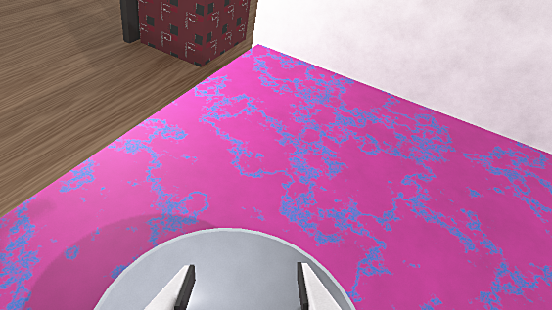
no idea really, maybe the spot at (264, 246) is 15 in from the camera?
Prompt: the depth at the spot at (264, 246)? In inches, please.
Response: Approx. 12 in.

